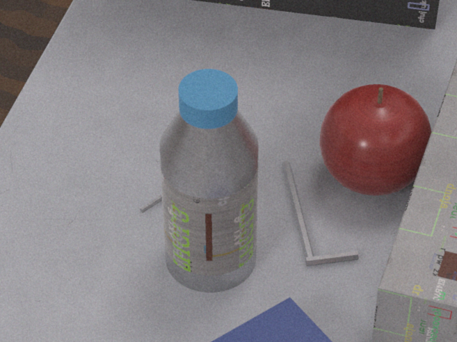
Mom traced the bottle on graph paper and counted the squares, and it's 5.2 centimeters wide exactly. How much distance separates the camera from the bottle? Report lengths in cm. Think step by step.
Physical size ≈ 5.2 cm (as stated)
Edges: (161, 180), (257, 180)
Size in the image = 257 − 161 = 96 px
Focal length ≈ 1550 px
Depth = focal length × physical size ÷ size in the image = 1550 × 5.2 ÷ 96 = 84.0 cm
